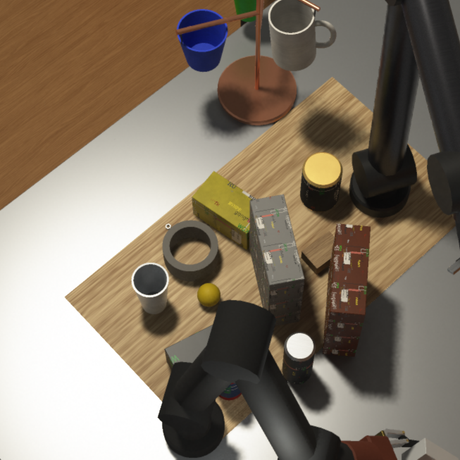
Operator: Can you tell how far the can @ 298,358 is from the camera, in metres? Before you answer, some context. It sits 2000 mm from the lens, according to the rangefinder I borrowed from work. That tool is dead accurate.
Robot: 2 m
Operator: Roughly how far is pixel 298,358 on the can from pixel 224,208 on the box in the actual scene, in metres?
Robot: 0.34 m
